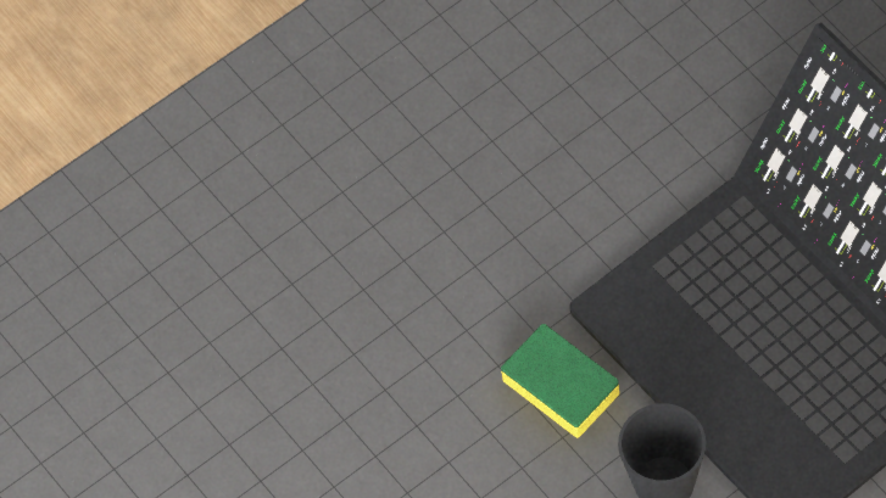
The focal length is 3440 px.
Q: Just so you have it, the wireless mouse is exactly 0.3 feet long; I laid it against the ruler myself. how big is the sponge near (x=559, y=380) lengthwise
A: Around 0.3 feet
